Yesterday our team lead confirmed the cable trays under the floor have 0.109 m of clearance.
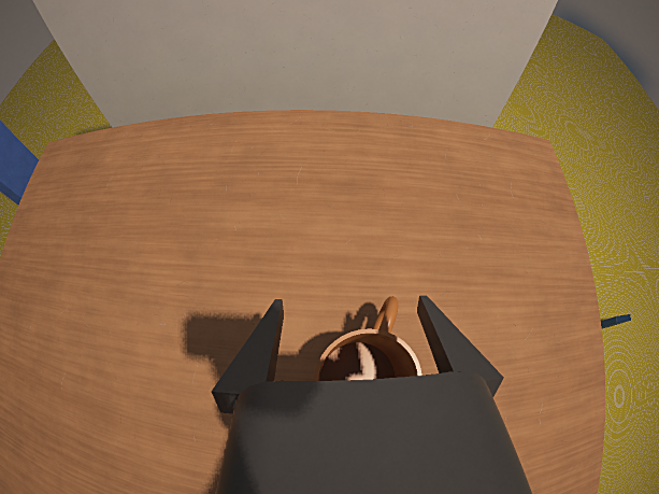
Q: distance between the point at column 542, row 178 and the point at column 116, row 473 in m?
0.676
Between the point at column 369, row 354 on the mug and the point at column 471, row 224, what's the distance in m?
0.195
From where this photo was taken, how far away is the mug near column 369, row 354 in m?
0.281
